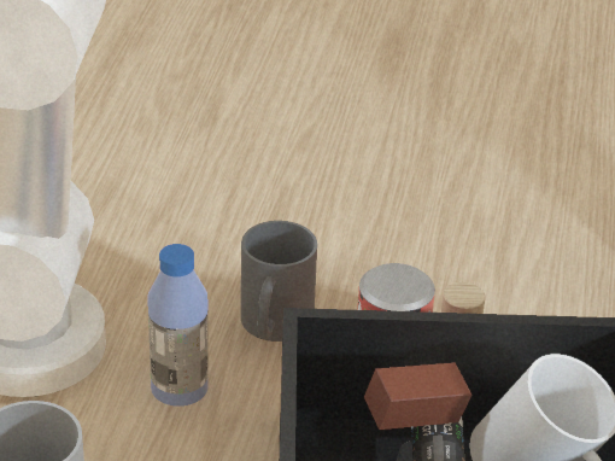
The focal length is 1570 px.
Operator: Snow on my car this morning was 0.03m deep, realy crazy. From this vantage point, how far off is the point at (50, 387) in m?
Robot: 1.41
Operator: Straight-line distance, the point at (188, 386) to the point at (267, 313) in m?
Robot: 0.1
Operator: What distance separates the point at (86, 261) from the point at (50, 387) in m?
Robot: 0.2
